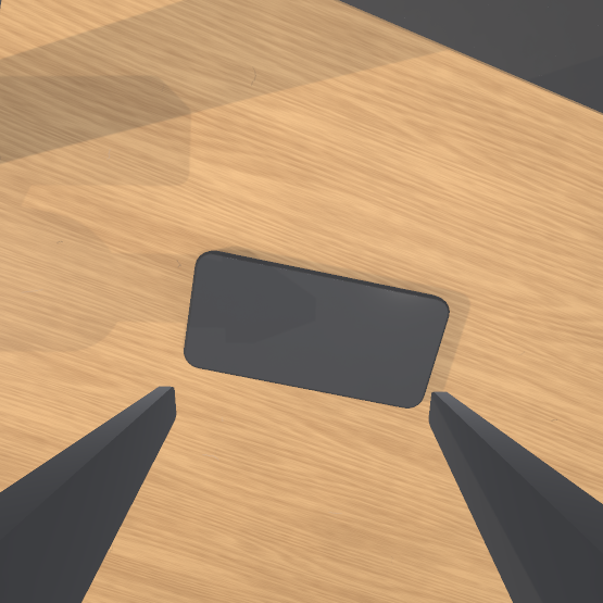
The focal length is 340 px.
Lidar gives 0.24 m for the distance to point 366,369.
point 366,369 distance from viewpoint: 0.24 m
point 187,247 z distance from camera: 0.232 m
